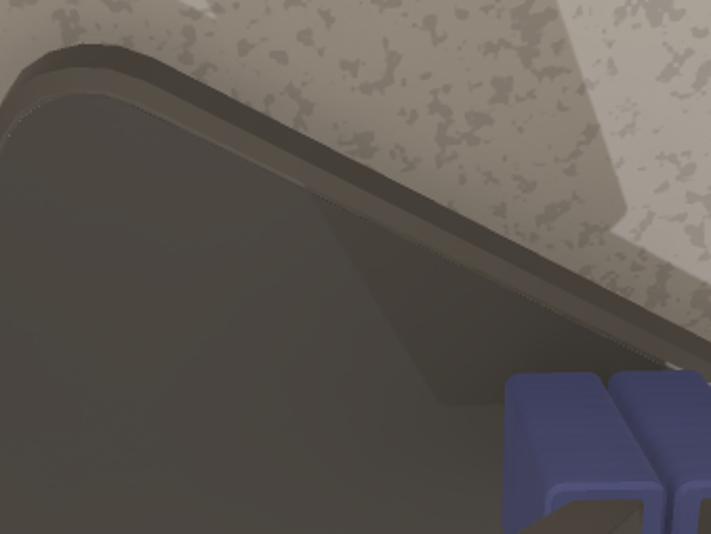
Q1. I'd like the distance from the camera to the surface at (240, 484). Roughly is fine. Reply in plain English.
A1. In camera coordinates, the surface at (240, 484) has a depth of 13 cm.

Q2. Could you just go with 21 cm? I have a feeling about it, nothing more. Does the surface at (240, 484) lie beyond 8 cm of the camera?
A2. Yes

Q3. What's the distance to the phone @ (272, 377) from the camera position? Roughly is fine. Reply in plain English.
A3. The depth of the phone @ (272, 377) is 12 cm.

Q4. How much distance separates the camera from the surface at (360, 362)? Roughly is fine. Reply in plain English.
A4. The z-distance from the camera to the surface at (360, 362) is 12 cm.

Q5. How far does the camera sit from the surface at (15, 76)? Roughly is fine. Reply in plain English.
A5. The range from the camera to the surface at (15, 76) is 10 cm.

